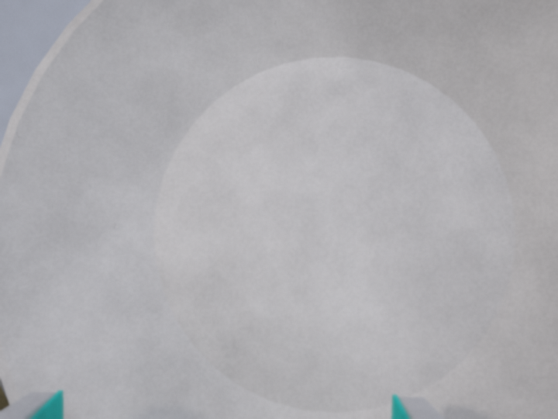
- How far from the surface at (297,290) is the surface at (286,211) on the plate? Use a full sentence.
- The straight-line distance between the surface at (286,211) on the plate and the surface at (297,290) is 0.023 m.
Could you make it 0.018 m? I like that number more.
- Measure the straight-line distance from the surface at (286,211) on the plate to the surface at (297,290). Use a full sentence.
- The 3D distance between the surface at (286,211) on the plate and the surface at (297,290) comes to 0.023 m.
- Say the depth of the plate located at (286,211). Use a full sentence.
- Measured from the camera, the plate located at (286,211) is 0.136 m away.
